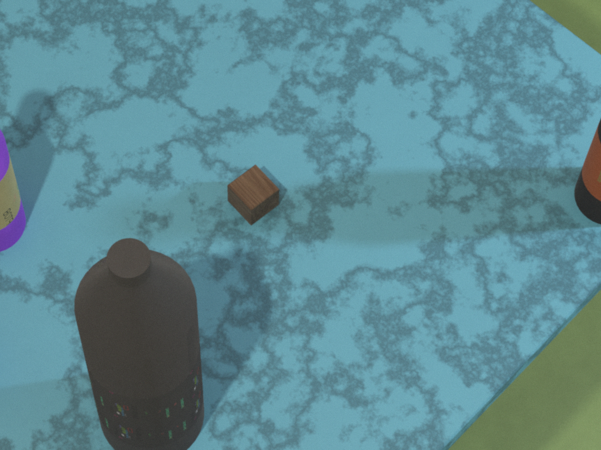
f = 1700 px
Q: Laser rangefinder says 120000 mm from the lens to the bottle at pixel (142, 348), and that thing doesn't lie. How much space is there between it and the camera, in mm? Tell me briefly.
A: I think there's been a mix-up: it looks like 1196 mm, not 120000 mm.
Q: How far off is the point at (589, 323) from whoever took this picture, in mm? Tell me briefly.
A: The camera is 2310 mm from the point at (589, 323).
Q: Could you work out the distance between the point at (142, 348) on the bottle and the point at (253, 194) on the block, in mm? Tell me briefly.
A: I get 320 mm.
